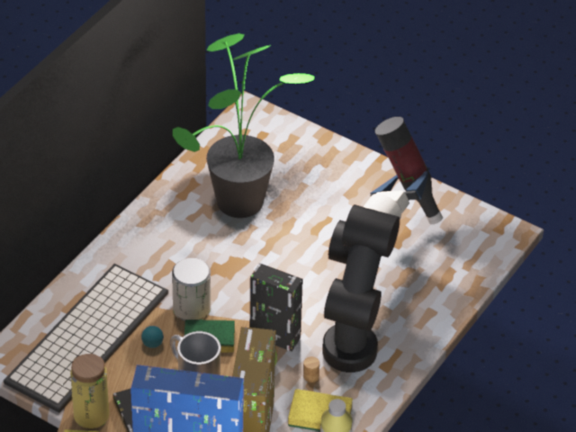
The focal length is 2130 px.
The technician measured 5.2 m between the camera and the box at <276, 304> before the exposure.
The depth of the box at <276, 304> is 5.2 m.
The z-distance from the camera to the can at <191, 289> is 5.27 m.
